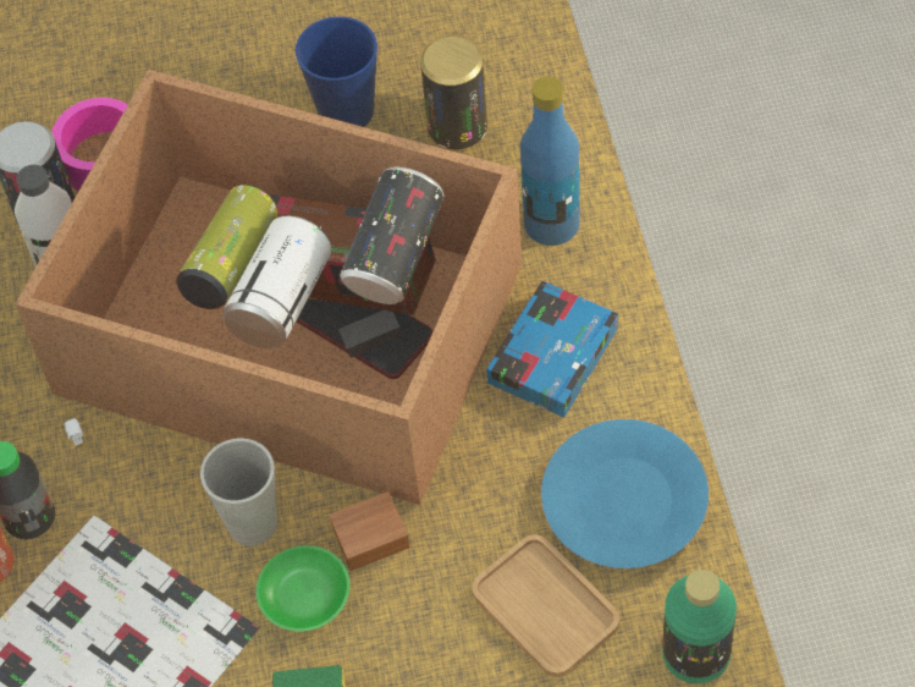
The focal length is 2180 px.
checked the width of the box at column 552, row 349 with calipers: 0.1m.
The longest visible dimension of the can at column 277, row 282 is 0.14m.
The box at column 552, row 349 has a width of 0.1m.
